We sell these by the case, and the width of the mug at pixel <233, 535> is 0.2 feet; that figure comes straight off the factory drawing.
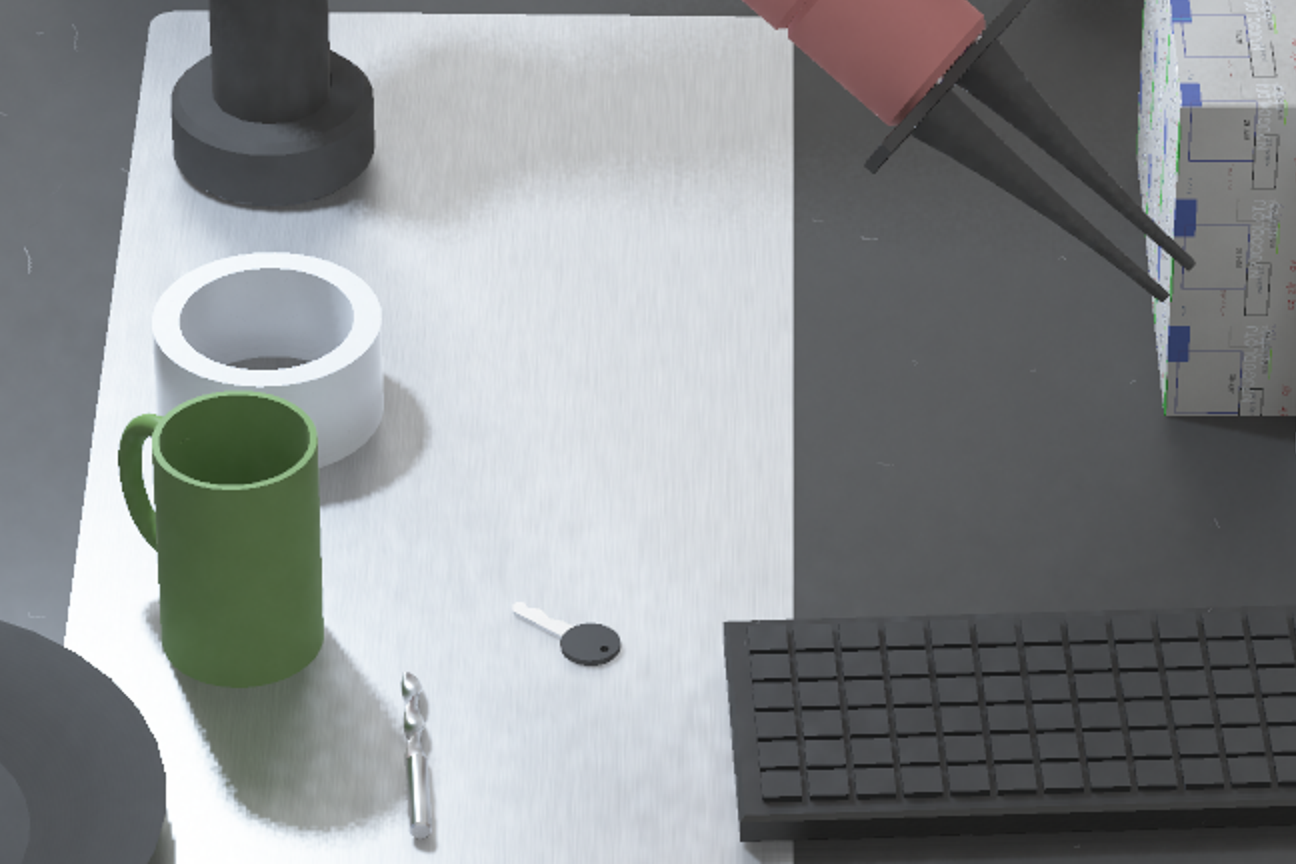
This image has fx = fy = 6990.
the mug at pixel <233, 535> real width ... 0.2 feet.
